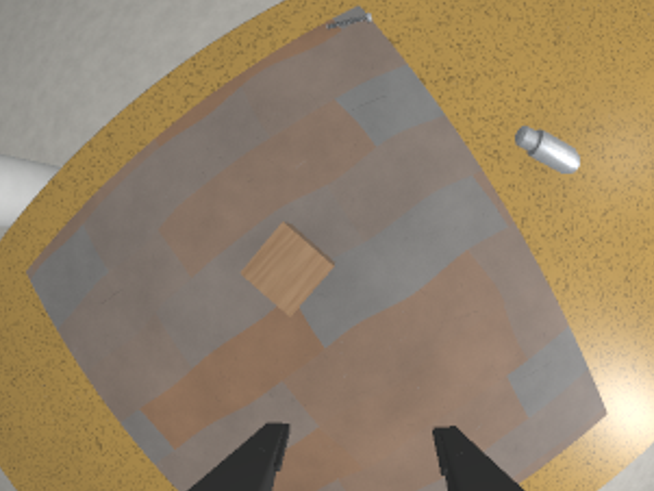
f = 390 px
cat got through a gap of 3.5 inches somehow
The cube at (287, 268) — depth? 8.6 inches
